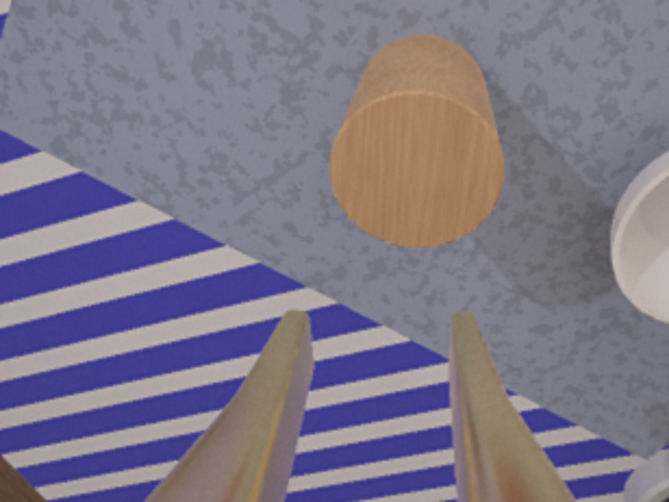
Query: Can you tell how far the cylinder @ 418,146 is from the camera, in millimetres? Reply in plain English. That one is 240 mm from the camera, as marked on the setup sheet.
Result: From what you told me, 240 mm.
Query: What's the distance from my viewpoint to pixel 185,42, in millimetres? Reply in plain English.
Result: It's 345 mm away.
